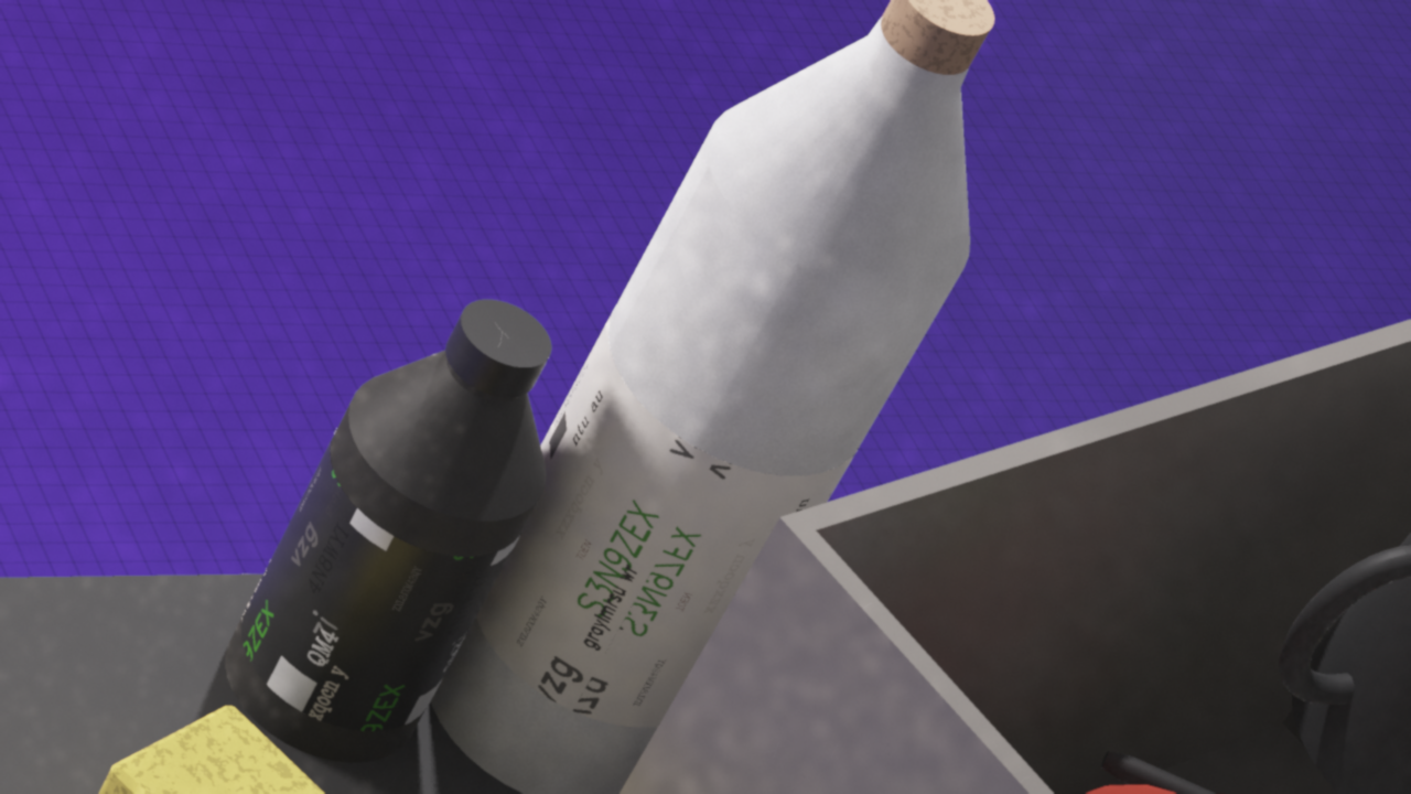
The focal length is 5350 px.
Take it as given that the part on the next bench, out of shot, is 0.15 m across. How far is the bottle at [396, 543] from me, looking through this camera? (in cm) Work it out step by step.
Real size ≈ 6.6 cm
Edges: (311, 478), (498, 575)
Size in the image = √((498 − 311)² + (575 − 478)²) = 211 px
Depth = focal length × real size / size in the image = 5350 × 6.6 / 211 = 167.3 cm
